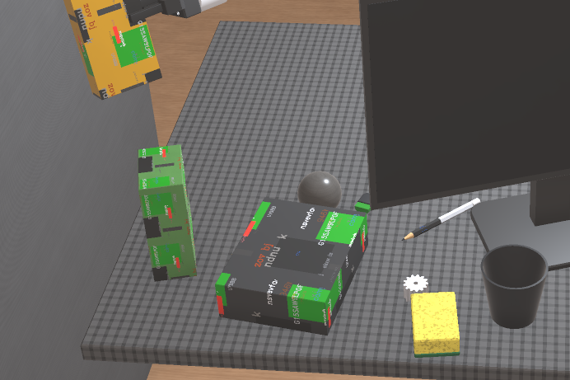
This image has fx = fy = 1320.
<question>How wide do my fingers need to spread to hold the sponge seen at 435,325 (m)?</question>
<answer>0.06 meters</answer>
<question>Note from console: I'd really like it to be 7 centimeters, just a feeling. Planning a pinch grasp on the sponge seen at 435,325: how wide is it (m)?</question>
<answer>0.06 meters</answer>
